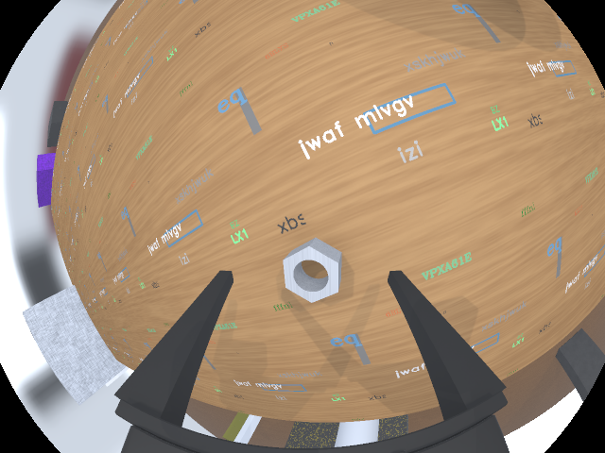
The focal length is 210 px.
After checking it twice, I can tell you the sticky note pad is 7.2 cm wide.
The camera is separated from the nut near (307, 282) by 12.7 cm.
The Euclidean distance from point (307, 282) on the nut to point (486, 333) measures 16 cm.
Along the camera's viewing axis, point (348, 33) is 8.8 cm out.
